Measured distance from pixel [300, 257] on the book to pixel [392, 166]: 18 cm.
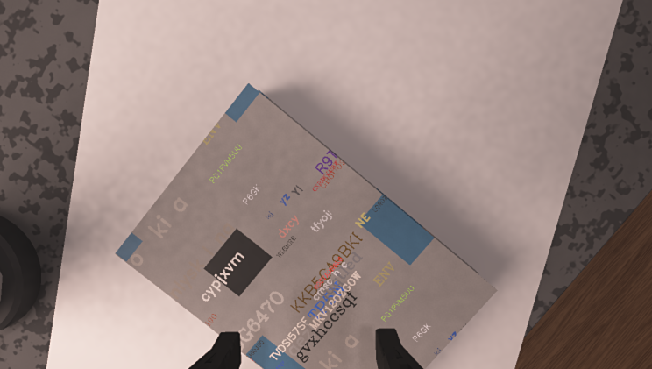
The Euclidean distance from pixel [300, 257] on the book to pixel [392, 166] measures 18 cm.
